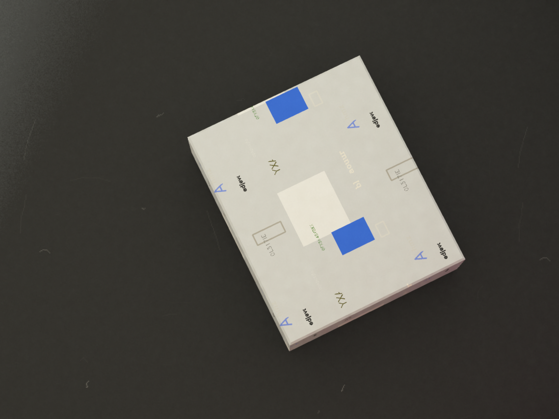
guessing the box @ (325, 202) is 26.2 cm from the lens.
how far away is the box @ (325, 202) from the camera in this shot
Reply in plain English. About 53.3 cm from the camera.
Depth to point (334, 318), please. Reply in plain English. Approximately 52.6 cm.
